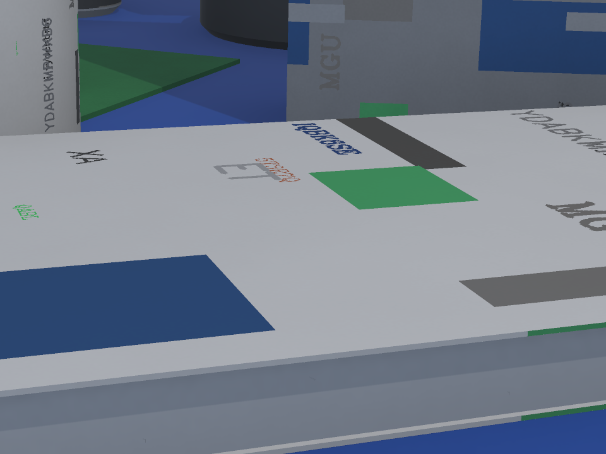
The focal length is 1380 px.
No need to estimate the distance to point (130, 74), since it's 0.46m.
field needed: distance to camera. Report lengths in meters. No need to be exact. 0.46
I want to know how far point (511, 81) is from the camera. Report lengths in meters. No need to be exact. 0.38
